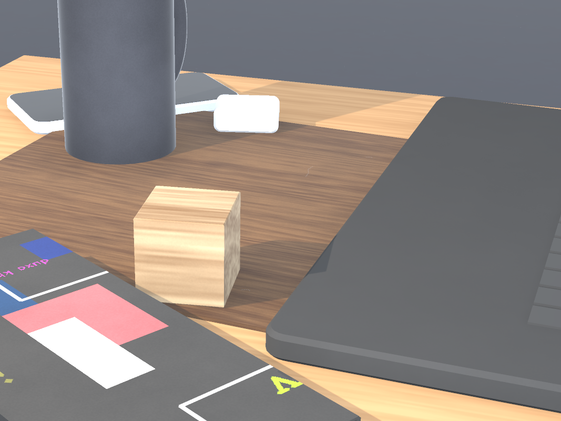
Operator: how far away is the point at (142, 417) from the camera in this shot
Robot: 0.387 metres.
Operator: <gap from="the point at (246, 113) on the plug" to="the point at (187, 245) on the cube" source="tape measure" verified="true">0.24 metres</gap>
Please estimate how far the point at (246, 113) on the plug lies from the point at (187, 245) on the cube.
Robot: 0.24 metres.
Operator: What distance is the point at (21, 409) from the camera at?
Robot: 0.396 metres.
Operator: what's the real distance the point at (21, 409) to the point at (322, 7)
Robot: 3.774 metres.
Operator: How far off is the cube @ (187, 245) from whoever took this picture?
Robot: 0.503 metres.
